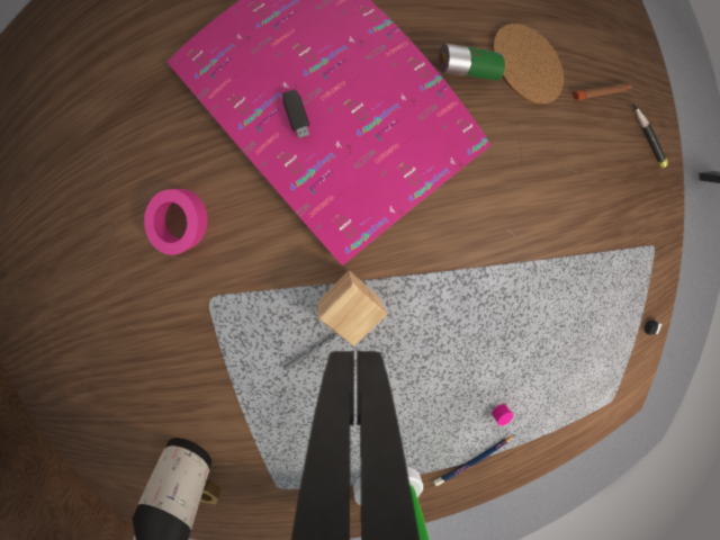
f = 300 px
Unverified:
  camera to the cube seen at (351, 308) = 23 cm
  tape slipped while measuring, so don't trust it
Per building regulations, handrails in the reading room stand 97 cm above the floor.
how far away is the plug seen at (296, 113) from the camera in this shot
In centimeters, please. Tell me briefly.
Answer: It's roughly 18 cm from the lens.
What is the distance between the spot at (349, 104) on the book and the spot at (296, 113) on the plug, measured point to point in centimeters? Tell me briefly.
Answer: Around 4 cm, point to point.
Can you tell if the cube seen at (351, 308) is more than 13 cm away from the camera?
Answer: Yes
